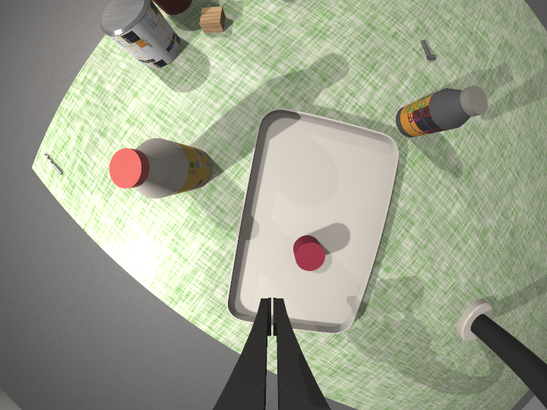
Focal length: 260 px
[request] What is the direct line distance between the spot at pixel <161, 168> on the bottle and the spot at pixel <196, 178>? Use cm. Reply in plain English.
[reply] roughly 7.6 centimeters
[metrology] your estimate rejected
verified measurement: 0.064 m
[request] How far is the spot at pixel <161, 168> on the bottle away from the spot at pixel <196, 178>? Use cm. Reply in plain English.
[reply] From what you told me, 6.4 centimeters.
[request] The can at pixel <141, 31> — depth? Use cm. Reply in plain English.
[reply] 18.1 centimeters from the camera.
